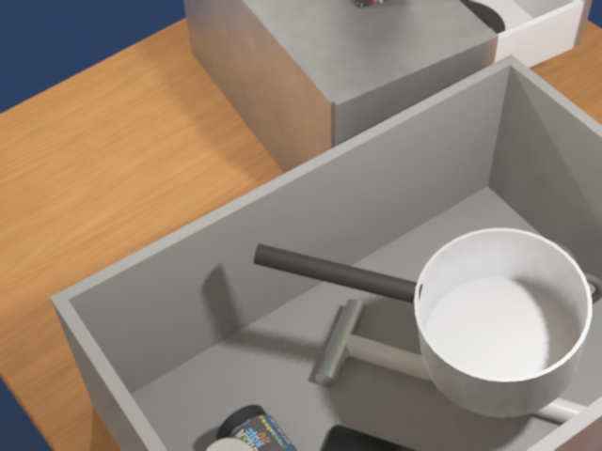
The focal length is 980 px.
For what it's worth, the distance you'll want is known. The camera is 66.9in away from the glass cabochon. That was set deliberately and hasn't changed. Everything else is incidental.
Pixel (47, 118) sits 55.9in from the camera.
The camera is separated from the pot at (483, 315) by 41.4in.
